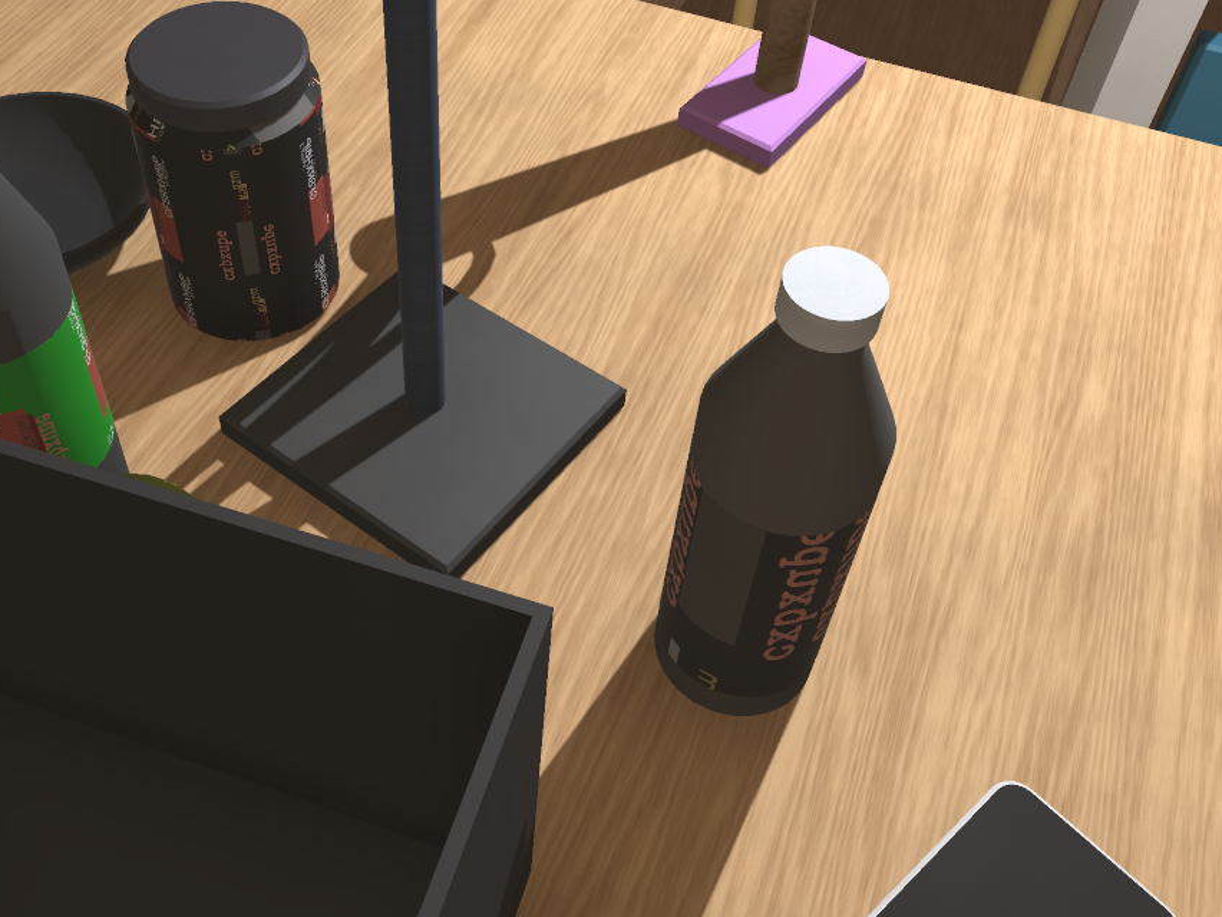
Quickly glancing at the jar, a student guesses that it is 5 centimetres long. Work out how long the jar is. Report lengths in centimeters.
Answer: Looks like 15 centimetres.
